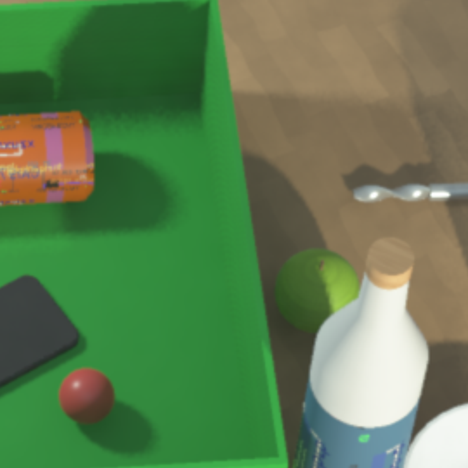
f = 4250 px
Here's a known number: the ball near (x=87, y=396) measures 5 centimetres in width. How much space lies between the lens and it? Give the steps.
Physical span = 5.0 cm, as given
Endpoints: (67, 415), (106, 376)
Span in pixels = √((106 - 67)² + (415 - 376)²) = 55 px
Distance = focal length × physical span / span in pixels = 4250 × 5.0 / 55 = 386.4 cm
